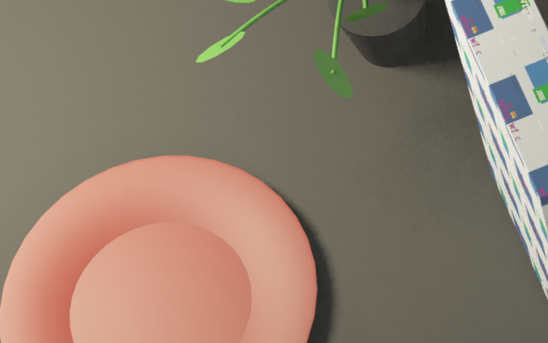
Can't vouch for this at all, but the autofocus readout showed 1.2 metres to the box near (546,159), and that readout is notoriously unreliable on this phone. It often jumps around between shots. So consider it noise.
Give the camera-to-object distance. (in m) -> 1.64 metres
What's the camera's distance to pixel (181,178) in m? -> 2.02 metres
